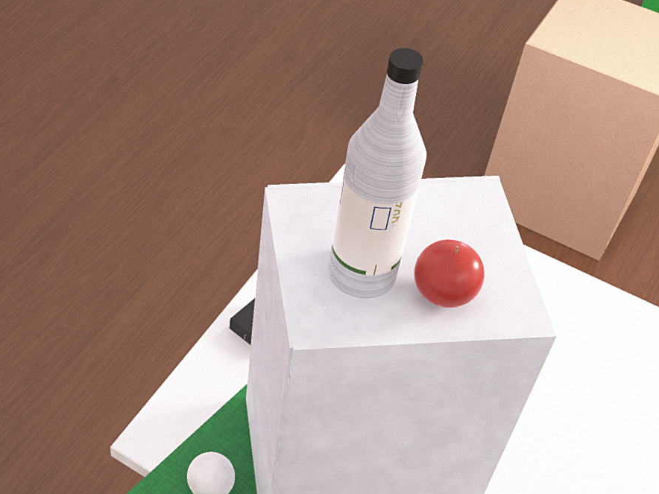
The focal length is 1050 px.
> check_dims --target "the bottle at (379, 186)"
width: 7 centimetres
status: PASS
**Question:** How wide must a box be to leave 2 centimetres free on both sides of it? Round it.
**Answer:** It works out to 11 centimetres.

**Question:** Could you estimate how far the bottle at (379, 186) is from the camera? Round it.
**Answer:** 96 centimetres from the camera.

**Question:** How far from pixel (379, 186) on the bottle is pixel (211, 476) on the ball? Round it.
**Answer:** Straight line: 56 centimetres.

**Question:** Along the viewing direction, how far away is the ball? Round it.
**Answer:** The depth is 136 centimetres.

